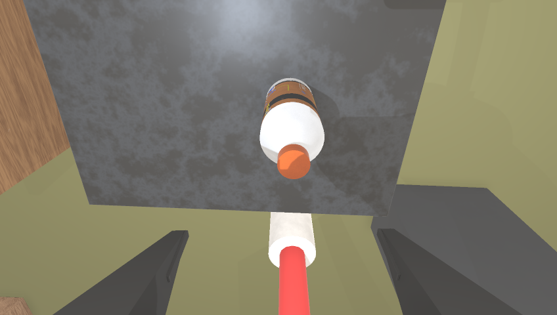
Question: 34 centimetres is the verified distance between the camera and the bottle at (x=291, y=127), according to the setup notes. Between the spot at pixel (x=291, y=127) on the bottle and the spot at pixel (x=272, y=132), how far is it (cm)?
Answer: 2.5

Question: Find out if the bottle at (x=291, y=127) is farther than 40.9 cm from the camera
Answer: no

